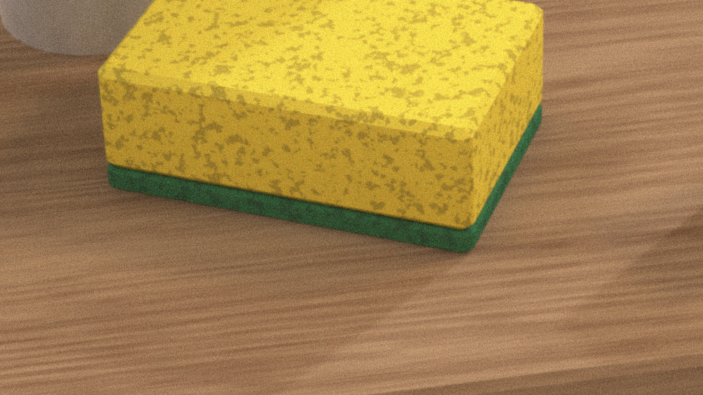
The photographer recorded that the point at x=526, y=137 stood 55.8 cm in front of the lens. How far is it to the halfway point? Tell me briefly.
It works out to 27.9 cm.

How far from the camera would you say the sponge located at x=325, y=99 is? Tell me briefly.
Depth: 52.8 cm.

